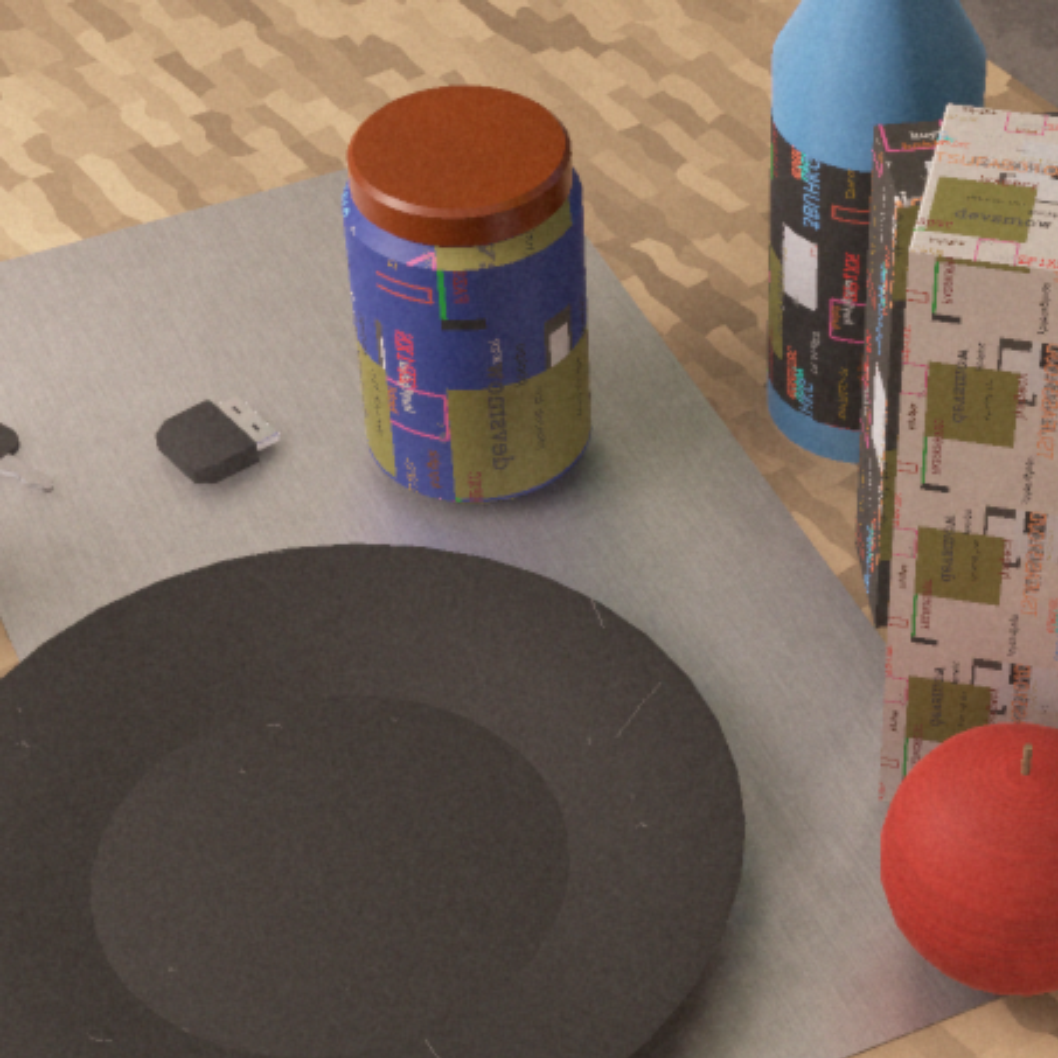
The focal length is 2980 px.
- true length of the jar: 137 millimetres
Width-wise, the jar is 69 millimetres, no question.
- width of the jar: 69 millimetres
